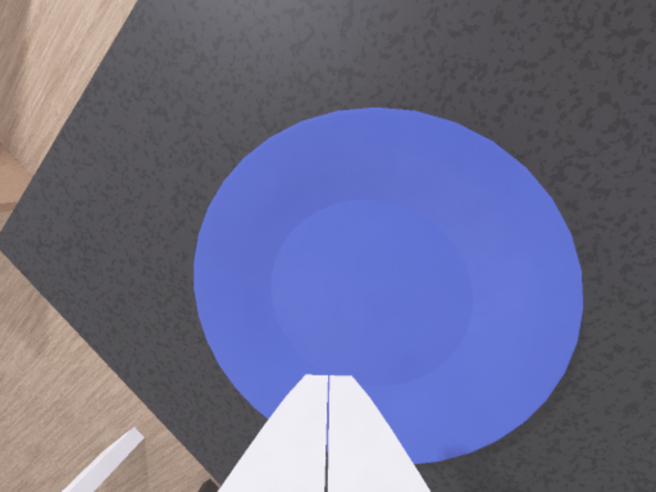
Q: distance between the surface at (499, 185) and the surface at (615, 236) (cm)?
Around 8.1cm, point to point.

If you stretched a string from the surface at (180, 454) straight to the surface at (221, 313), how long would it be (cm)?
~164.8cm

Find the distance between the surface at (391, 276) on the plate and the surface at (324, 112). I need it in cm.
roughly 12cm

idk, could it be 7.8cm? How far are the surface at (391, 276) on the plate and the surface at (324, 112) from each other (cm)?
They're about 12cm apart.

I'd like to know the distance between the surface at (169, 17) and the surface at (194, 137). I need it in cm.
I get 7.8cm.

